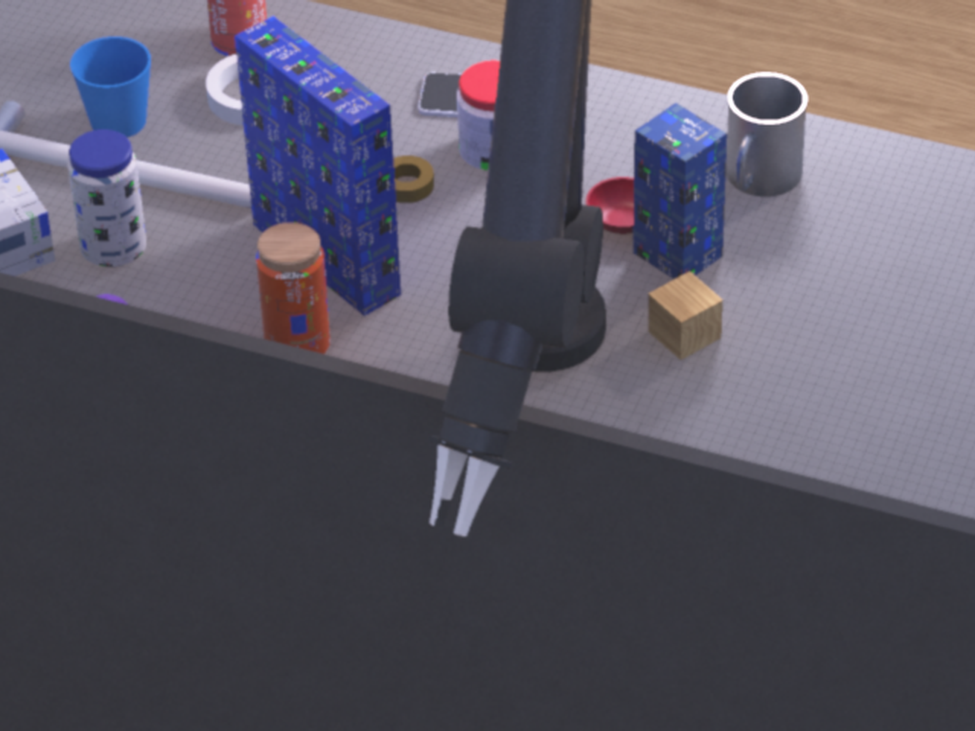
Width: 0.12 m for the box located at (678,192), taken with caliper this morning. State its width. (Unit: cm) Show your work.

Physical size ≈ 12.0 cm (given)
No estimate is needed, so the answer is 12.0 cm.
